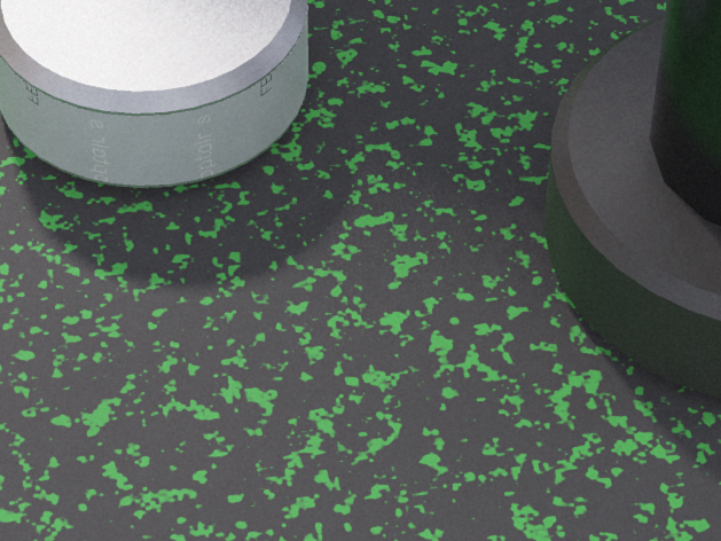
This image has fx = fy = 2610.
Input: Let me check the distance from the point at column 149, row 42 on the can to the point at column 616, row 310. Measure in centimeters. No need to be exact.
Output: 14
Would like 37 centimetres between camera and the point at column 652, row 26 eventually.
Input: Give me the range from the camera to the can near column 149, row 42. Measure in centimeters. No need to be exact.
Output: 67
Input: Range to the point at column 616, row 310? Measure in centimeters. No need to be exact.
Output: 64
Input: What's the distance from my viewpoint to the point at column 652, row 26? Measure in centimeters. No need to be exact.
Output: 68
